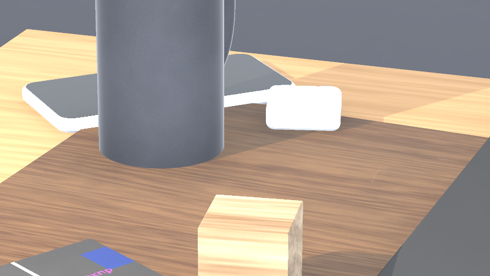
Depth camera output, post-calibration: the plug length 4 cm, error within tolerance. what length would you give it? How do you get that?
Physical size = 4.0 cm (your figure)
No estimate is needed, so the answer is 4.0 cm.
